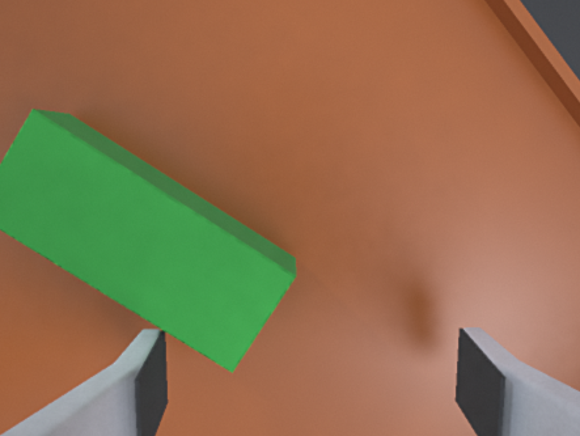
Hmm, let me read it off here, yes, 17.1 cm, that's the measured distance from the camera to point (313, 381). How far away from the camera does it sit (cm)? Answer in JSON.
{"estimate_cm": 17.1}
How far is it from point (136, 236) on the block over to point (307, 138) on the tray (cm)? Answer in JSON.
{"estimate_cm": 5.4}
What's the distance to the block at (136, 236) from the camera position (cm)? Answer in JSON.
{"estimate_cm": 14.1}
